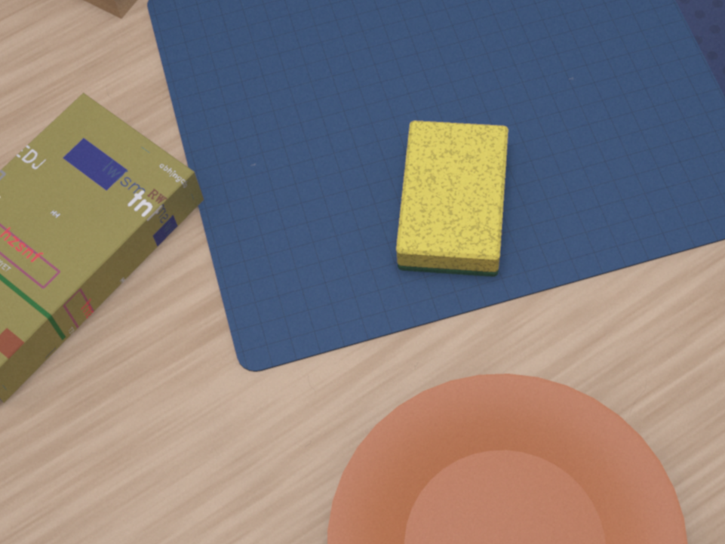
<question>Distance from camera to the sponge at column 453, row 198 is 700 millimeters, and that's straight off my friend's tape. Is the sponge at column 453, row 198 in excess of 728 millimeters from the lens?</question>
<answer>No</answer>
